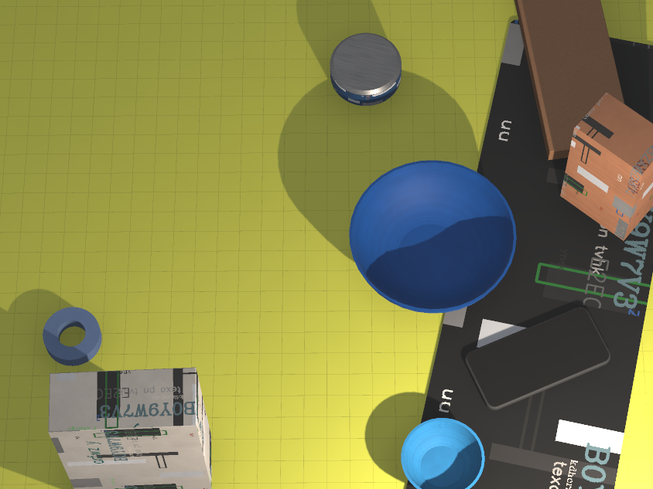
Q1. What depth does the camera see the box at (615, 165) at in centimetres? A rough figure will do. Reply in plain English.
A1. The camera is separated from the box at (615, 165) by 213 centimeters.

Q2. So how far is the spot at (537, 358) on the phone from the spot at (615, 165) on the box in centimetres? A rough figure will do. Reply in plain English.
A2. The straight-line distance between the spot at (537, 358) on the phone and the spot at (615, 165) on the box is 24 centimeters.

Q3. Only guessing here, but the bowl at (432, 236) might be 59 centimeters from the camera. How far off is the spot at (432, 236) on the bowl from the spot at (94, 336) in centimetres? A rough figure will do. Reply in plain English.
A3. The straight-line distance between the spot at (432, 236) on the bowl and the spot at (94, 336) is 40 centimeters.

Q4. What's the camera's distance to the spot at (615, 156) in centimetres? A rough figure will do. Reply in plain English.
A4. The spot at (615, 156) has a depth from the camera of 212 centimeters.

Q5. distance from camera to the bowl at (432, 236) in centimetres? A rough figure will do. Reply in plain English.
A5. The range from the camera to the bowl at (432, 236) is 226 centimeters.

